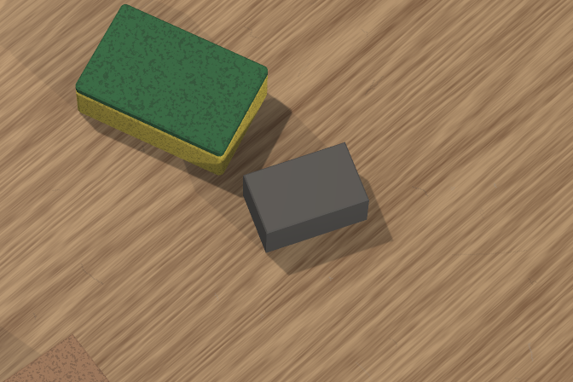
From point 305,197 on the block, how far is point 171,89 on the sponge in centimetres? 10 cm
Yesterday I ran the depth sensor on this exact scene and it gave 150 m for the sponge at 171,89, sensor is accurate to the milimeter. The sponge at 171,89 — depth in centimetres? About 152 cm, going by the photo. Is 150 m a typo?
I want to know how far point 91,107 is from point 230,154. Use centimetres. 8 cm
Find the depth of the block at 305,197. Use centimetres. 150 cm
